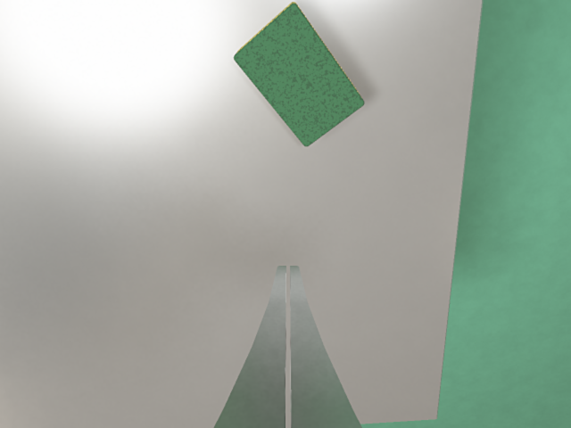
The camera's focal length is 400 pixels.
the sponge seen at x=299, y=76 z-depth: 0.346 m
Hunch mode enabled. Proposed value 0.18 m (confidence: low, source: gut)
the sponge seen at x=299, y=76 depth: 0.346 m
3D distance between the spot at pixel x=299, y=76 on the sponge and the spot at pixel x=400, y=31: 0.102 m
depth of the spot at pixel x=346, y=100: 0.356 m
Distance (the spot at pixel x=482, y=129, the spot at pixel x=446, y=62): 0.814 m
